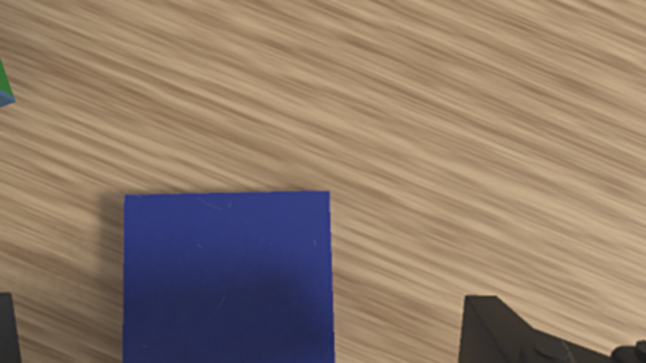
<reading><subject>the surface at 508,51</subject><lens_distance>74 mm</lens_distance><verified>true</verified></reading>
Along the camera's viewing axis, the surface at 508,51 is 74 mm out.
